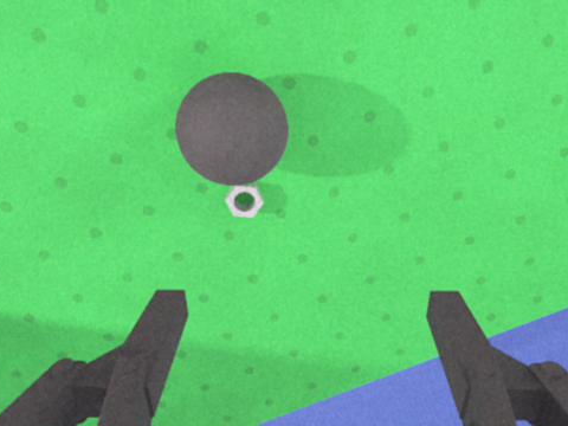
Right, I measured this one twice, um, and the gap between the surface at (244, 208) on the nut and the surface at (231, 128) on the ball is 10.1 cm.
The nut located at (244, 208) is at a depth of 35.9 cm.
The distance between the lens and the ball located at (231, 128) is 26.9 cm.
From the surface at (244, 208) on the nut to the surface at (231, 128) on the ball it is 10.1 cm.
